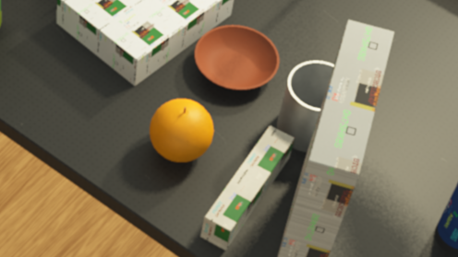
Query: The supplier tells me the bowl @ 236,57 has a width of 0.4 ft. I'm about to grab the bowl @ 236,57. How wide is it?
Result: 0.4 ft
